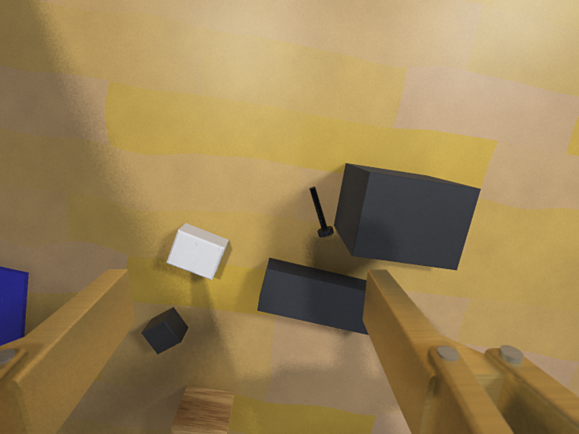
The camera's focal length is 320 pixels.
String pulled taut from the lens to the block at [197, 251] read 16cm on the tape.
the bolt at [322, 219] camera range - 16.7cm.
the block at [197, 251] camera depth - 16cm.
